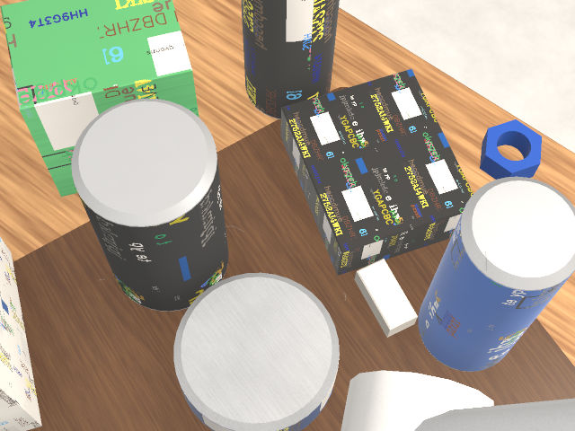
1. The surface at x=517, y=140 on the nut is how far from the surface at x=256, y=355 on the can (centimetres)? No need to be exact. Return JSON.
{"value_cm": 21}
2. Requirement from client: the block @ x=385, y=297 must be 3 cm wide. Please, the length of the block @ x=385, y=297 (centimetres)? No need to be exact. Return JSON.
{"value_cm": 4}
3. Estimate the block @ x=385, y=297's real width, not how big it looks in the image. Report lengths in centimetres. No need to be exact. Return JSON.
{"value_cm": 2}
